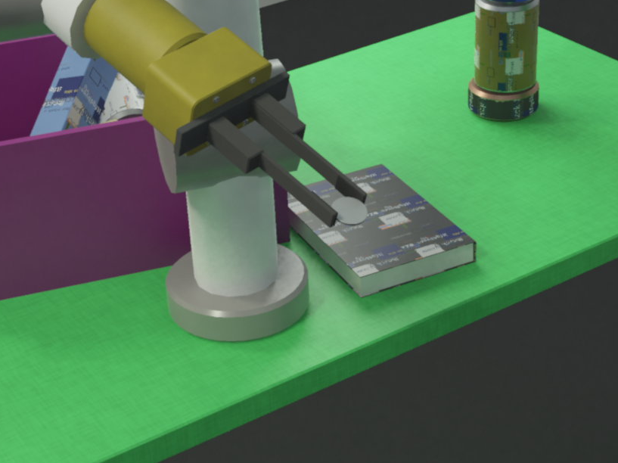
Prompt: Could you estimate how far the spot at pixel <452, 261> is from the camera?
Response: 1.432 meters

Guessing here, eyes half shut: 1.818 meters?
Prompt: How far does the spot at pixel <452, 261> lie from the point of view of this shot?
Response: 1.432 meters

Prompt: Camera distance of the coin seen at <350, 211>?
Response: 0.931 meters

